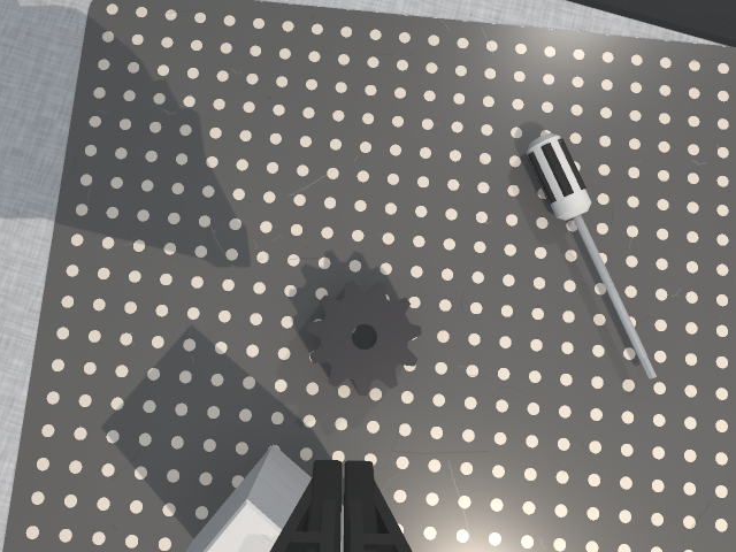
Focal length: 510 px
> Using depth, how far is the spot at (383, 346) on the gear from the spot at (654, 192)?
Around 159mm
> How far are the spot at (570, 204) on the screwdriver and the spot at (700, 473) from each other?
Around 140mm
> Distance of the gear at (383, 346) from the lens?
Around 219mm
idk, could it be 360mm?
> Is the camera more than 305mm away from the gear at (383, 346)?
Nope
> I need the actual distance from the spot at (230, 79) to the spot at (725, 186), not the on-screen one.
Around 253mm
